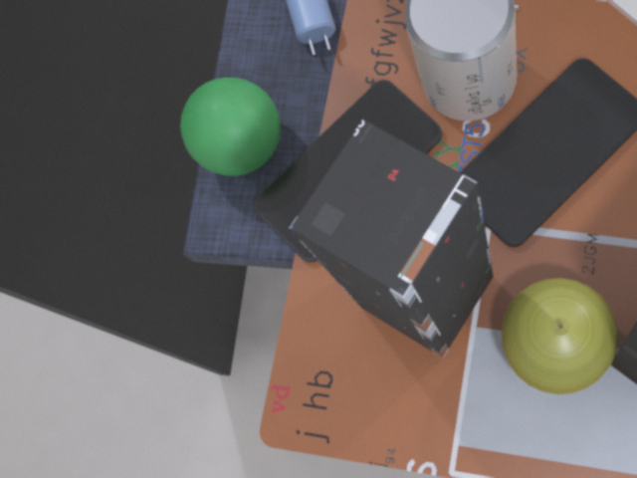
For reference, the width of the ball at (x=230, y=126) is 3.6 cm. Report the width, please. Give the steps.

Real size ≈ 3.6 cm (as stated)
Answer: 3.6 cm
